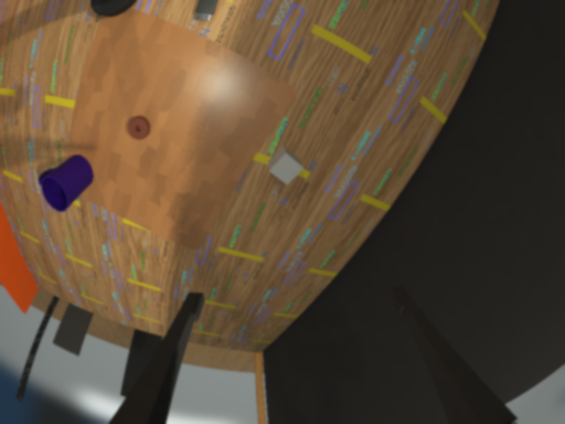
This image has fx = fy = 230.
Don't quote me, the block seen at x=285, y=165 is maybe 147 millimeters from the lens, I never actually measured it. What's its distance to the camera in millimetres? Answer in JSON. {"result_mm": 337}
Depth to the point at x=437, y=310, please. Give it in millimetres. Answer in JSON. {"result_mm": 287}
